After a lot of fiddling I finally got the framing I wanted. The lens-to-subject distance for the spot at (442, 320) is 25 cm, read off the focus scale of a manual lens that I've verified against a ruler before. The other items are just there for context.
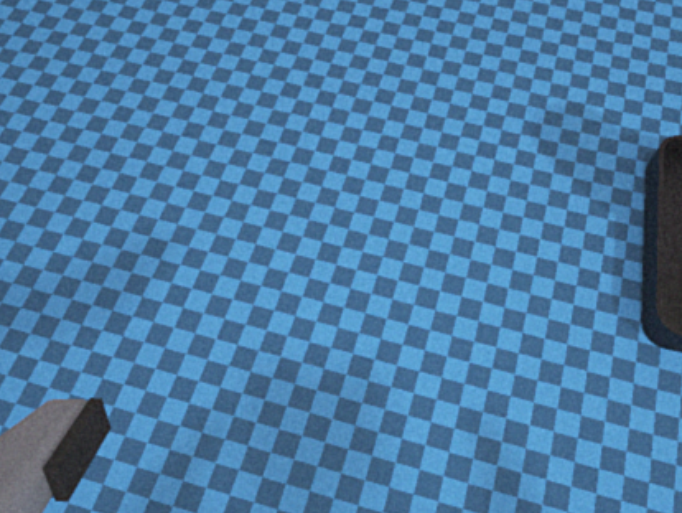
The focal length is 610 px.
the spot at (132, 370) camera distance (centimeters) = 25
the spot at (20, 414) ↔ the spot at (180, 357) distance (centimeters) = 6
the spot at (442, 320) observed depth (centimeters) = 25
